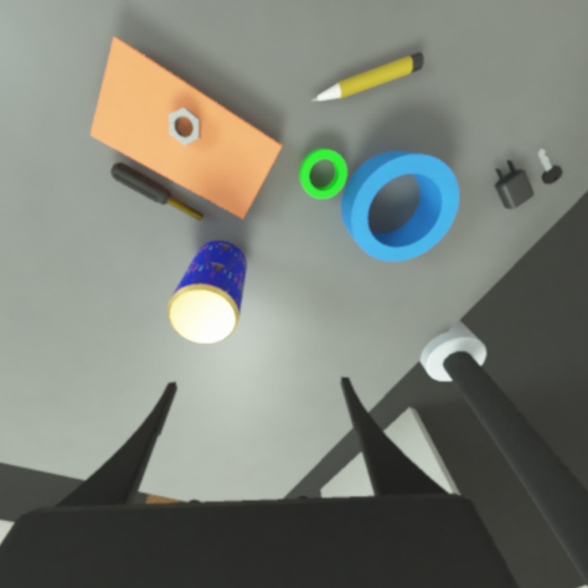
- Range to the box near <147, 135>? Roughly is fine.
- about 10 inches
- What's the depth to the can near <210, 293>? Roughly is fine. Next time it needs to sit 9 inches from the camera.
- about 10 inches
